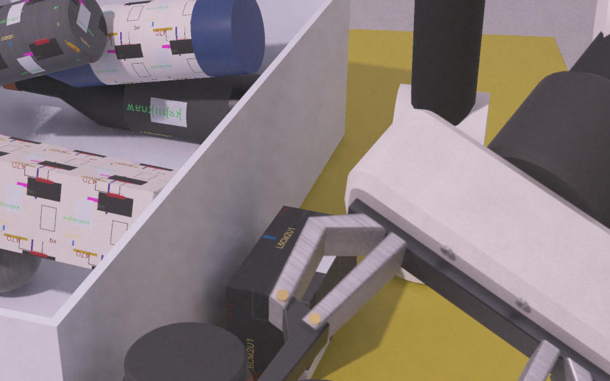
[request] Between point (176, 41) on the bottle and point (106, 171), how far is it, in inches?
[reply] Around 9.6 inches.
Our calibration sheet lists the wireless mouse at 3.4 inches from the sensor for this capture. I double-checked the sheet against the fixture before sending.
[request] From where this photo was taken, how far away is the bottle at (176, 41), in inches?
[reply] Around 38.8 inches.
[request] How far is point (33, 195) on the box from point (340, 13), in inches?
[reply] Around 15.7 inches.
